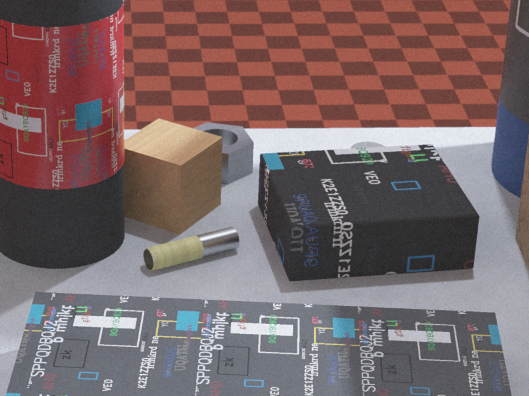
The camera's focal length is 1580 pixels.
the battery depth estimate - 70.3 centimeters
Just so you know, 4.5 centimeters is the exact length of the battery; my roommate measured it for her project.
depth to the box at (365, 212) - 69.3 centimeters
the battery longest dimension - 4.5 centimeters
